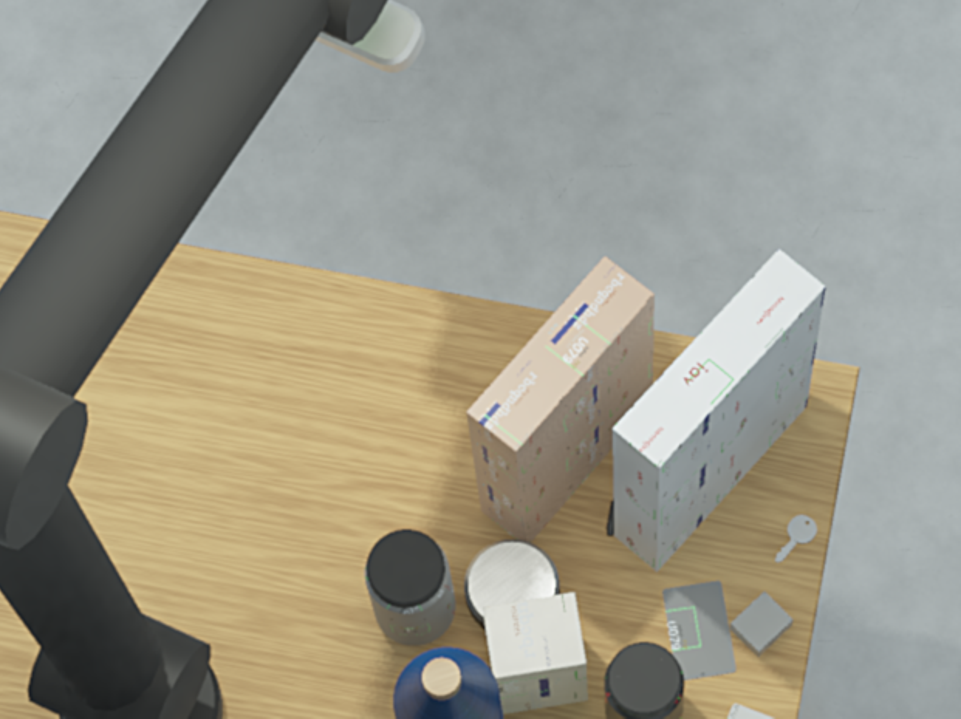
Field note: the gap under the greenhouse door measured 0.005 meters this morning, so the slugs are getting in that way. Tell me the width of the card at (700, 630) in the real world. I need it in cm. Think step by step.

Distance from the camera: about 293.7 cm
Endpoints: (671, 635), (727, 626)
Size in pixels = sqrt((727 - 671)^2 + (635 - 626)^2) = 57 px
Focal length: about 3270 px
Actual size = distance from the camera * size in pixels / focal length = 293.7 * 57 / 3270 = 5.1 cm
